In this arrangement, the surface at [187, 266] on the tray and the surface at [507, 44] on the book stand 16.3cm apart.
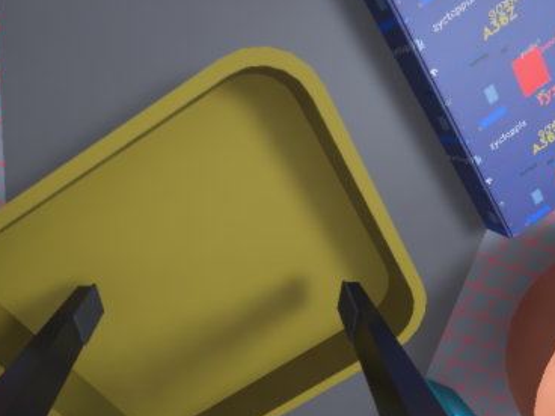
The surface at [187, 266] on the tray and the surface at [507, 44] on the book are 16.3cm apart.
